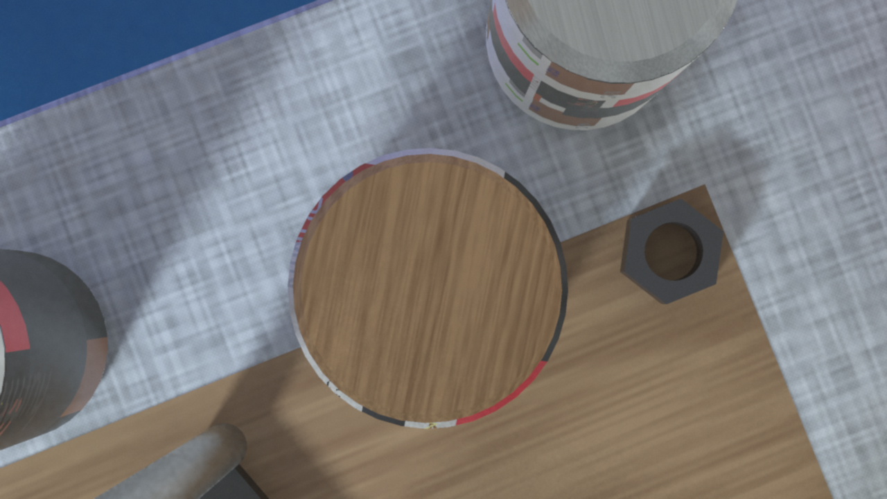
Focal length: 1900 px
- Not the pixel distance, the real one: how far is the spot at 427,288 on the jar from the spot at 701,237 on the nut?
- 129 millimeters.
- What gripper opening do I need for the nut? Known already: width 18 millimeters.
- 18 millimeters.
